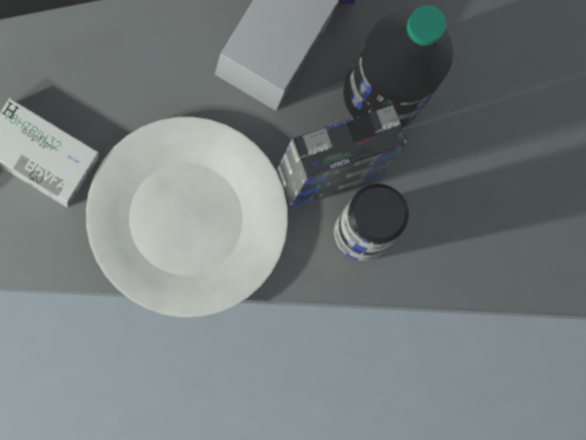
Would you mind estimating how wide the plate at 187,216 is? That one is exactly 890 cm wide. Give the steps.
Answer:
890 cm can't be right, so I'll go by the picture.
Distance ≈ 224.1 cm
Endpoints: (115, 146), (257, 287)
Apparent span = √((257 - 115)² + (287 - 146)²) = 200 px
Focal length ≈ 2420 px
Real span = distance × apparent span / focal length = 224.1 × 200 / 2420 = 18.5 cm
